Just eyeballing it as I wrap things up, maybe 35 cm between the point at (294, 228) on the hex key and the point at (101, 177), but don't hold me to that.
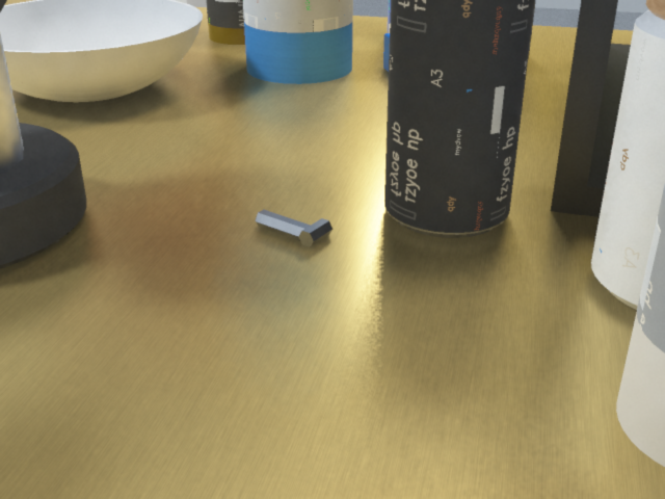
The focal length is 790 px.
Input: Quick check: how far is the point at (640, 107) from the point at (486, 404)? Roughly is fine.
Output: 13 cm.
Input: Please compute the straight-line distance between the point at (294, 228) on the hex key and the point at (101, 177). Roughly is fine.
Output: 14 cm.
